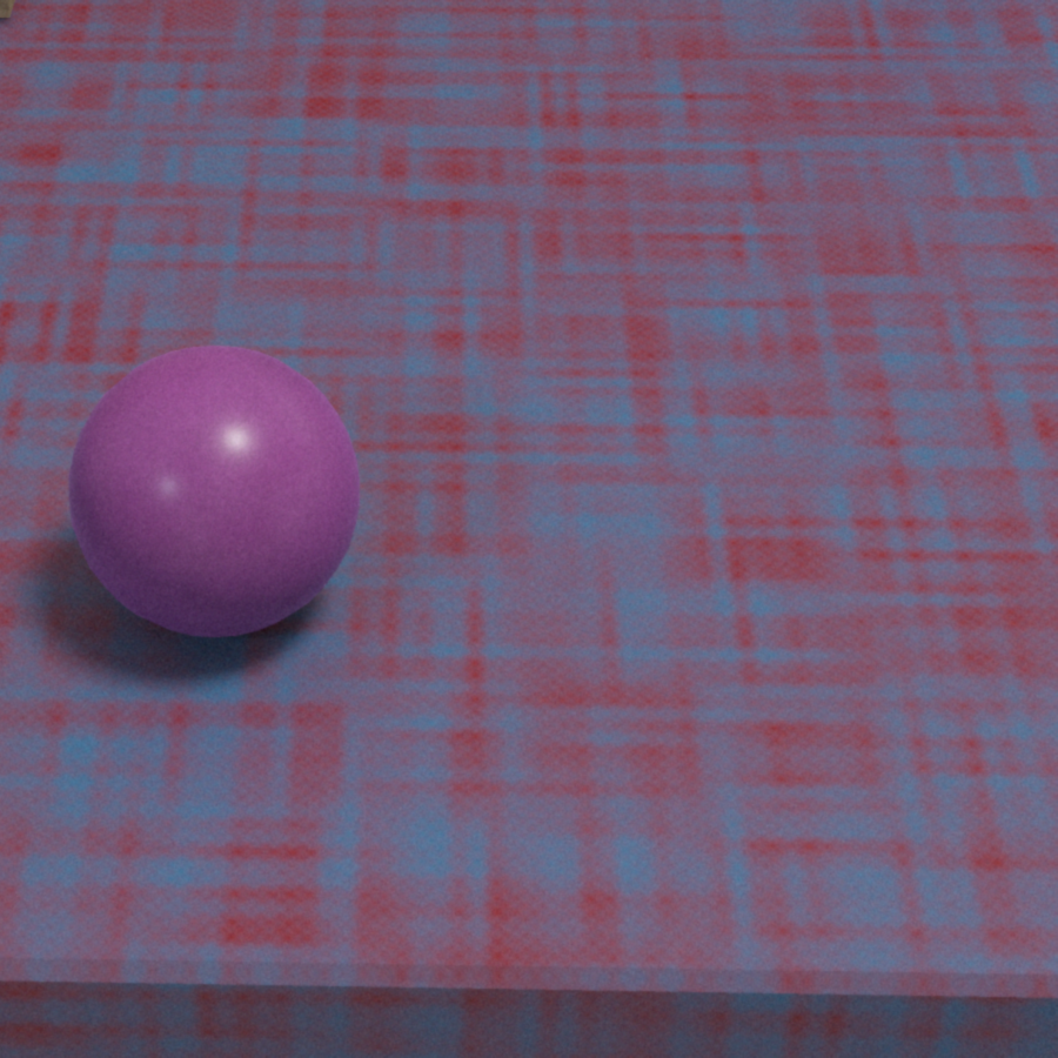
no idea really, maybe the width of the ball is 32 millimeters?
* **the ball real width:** 39 millimeters
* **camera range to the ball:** 334 millimeters
